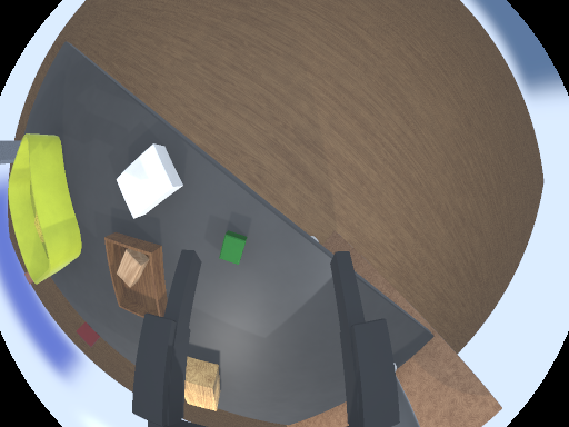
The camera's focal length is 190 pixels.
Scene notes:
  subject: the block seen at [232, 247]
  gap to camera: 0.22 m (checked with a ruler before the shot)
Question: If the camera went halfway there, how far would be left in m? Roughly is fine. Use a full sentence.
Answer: That would be 0.11 m.

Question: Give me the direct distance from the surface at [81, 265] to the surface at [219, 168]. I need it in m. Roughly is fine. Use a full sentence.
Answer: The surface at [81, 265] and the surface at [219, 168] are 0.39 m apart.

